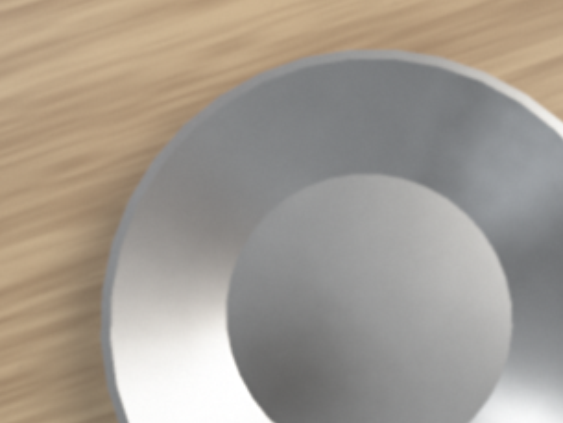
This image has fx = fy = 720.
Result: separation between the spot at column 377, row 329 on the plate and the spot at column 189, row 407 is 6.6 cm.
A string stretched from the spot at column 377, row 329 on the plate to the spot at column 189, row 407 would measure 6.6 cm.
